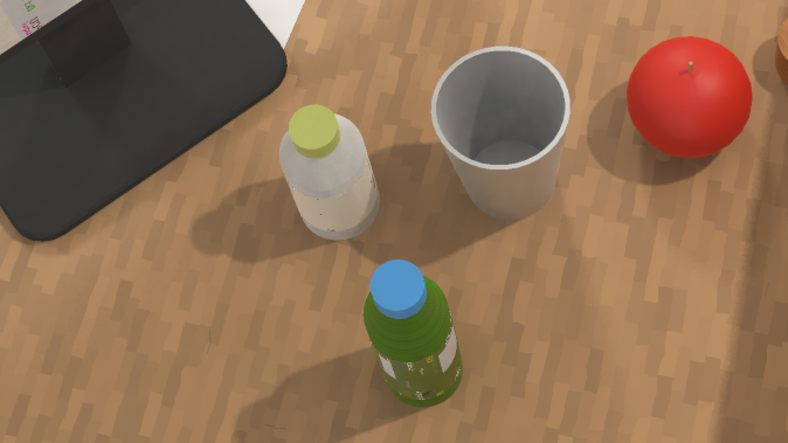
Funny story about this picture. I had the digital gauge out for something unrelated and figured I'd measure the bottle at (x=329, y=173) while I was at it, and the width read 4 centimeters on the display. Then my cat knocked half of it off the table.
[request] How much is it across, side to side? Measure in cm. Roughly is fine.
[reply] 4 centimeters.
